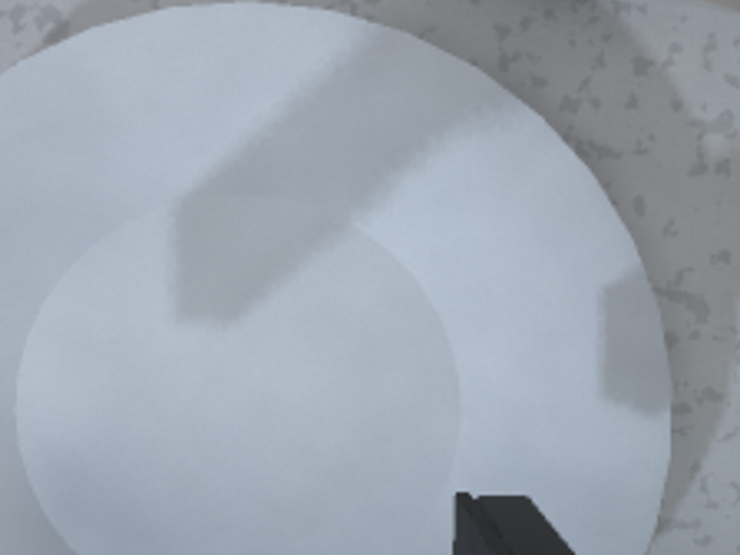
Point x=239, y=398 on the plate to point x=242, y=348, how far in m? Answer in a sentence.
In the real scene, point x=239, y=398 on the plate and point x=242, y=348 are separated by 0.011 m, point to point.
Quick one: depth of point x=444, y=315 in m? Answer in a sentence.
The depth of point x=444, y=315 is 0.222 m.
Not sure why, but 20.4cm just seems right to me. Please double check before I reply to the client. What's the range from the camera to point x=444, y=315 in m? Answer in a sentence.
In camera coordinates, point x=444, y=315 has a depth of 0.222 m.
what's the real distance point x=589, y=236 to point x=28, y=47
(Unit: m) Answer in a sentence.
Going straight from point x=589, y=236 to point x=28, y=47 covers 0.114 m.
